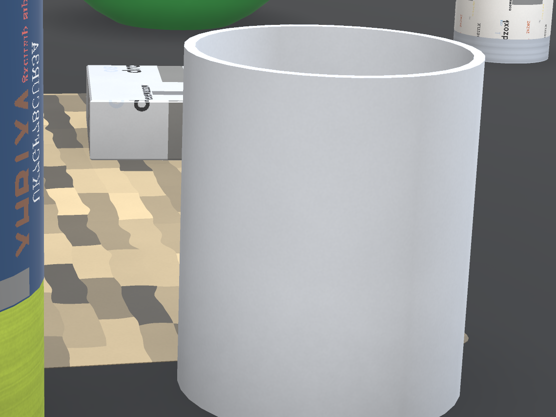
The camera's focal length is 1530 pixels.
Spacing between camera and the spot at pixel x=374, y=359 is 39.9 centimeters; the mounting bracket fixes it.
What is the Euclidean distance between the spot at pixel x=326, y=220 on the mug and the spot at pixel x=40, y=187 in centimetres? 7.2 centimeters
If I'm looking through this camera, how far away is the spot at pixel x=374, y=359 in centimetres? 39.9 centimeters
